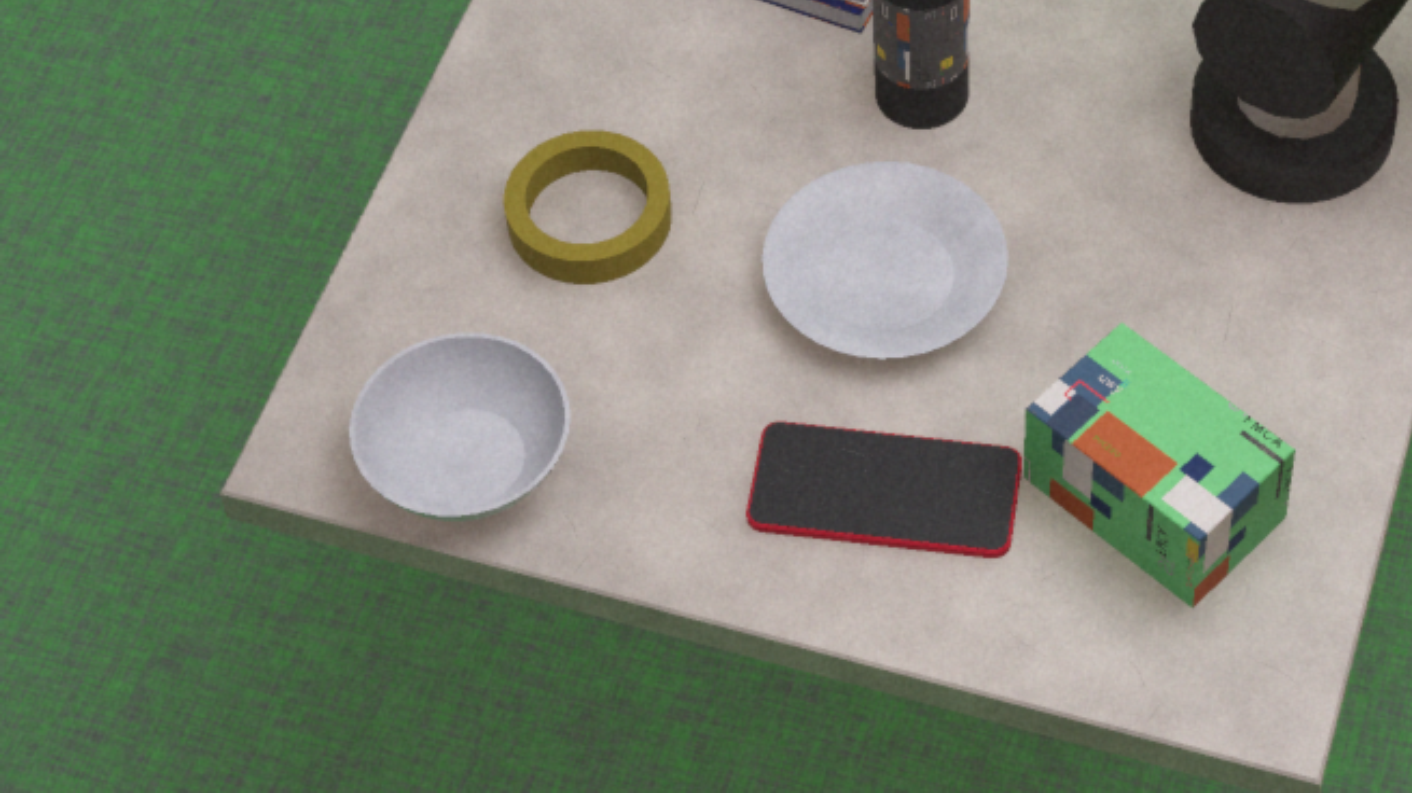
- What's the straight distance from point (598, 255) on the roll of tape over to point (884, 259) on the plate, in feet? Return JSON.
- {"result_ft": 0.6}
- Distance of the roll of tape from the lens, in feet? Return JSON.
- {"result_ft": 6.8}
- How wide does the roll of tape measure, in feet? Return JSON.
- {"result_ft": 0.3}
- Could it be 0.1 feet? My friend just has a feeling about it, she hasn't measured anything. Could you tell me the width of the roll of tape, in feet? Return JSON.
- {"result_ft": 0.3}
